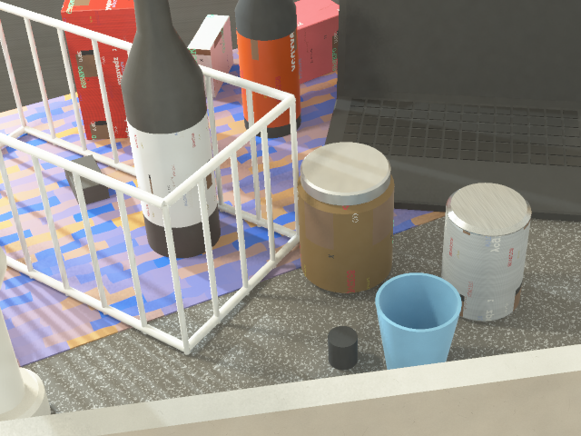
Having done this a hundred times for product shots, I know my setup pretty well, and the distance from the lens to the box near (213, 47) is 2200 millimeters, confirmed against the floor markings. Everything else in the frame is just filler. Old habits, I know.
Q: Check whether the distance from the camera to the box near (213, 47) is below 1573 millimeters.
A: nope
